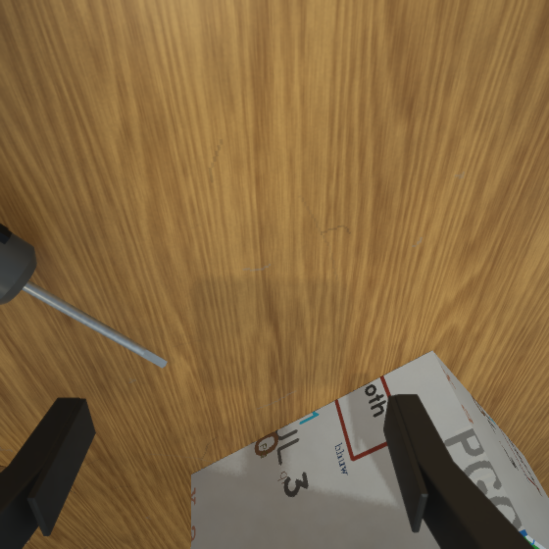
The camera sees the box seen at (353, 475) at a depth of 178 mm.
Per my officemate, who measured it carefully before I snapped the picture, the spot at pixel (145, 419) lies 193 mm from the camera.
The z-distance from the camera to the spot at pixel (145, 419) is 193 mm.
